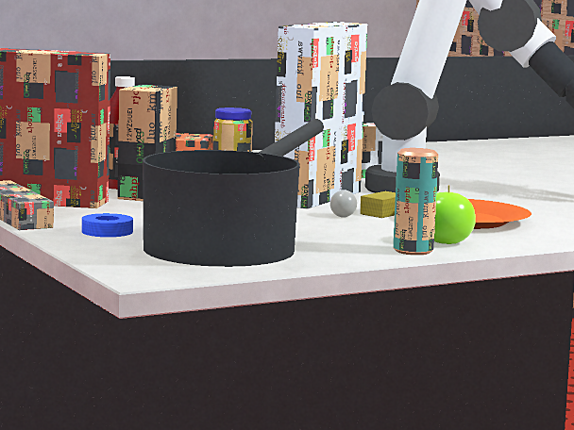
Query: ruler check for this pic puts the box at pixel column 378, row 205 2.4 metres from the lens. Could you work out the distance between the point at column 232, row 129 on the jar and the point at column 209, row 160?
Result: 0.59 metres.
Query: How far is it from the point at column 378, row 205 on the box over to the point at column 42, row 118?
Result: 0.56 metres.
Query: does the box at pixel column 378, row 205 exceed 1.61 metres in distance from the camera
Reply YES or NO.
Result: YES.
